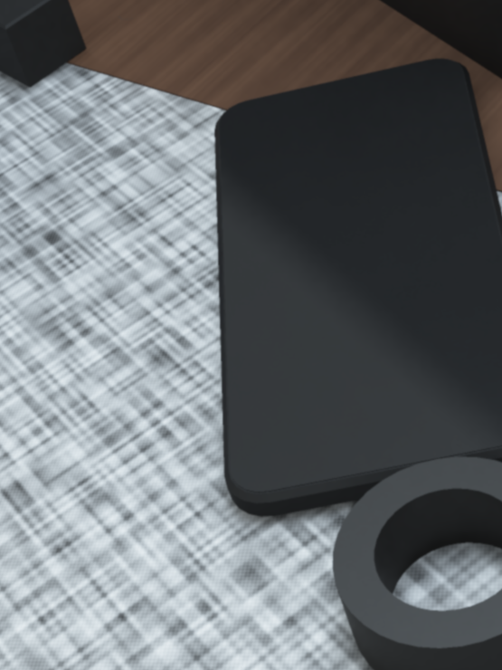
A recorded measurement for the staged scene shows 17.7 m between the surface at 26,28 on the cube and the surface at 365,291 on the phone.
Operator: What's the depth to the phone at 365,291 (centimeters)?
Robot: About 42.2 cm.
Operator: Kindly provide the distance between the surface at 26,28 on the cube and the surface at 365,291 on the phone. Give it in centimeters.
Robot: I think there's been a mix-up: it looks like 17.7 cm, not 17.7 m.
